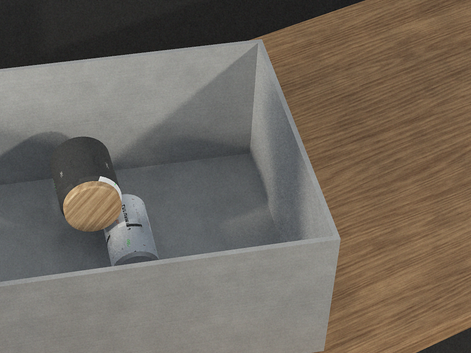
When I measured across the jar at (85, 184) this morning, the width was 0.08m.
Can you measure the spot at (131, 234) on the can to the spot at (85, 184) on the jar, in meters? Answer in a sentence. It comes to 0.09m.
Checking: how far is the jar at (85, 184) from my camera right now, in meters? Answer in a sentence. It's 1.73m away.
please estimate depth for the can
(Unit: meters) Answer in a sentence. The camera is 1.76m from the can.
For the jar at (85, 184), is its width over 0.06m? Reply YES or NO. YES.
